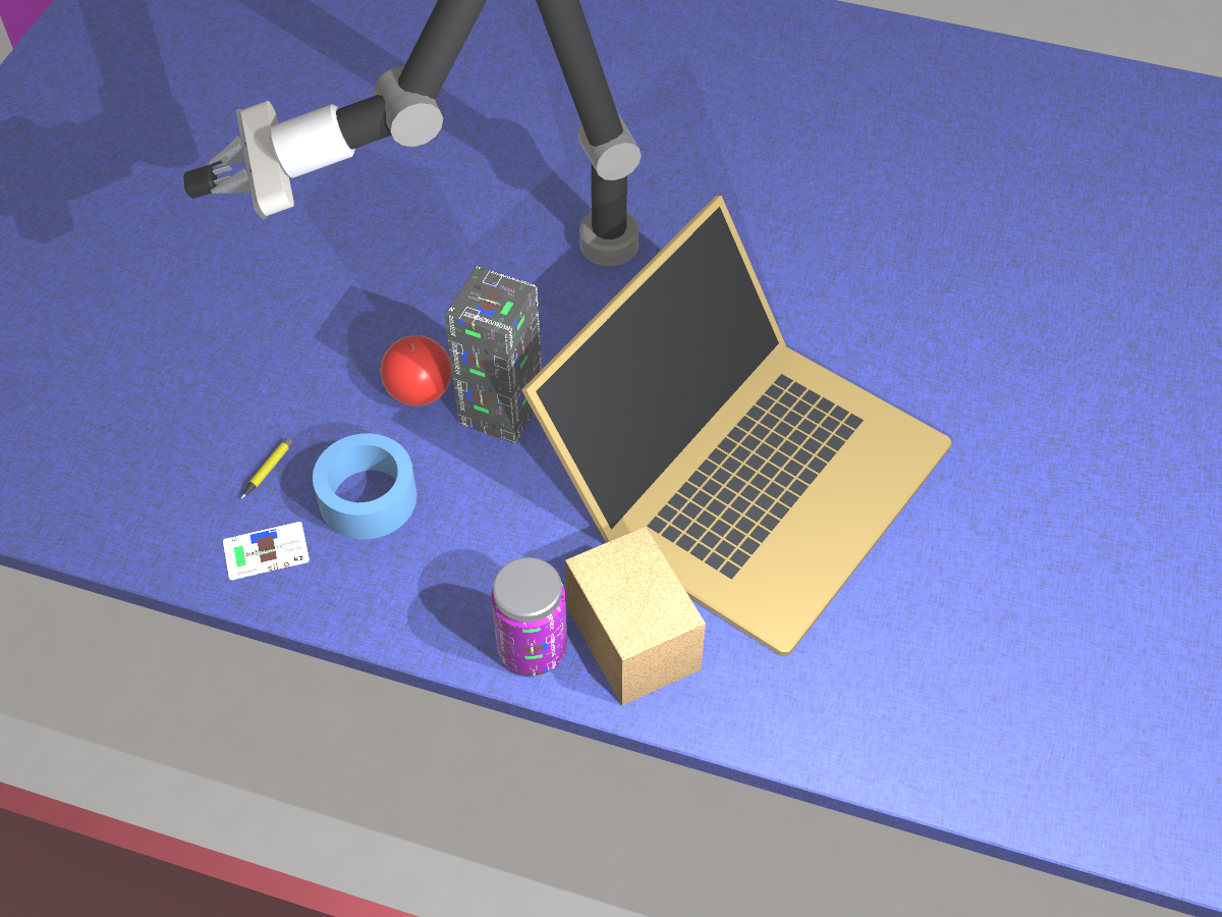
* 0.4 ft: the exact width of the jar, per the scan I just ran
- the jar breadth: 0.4 ft.
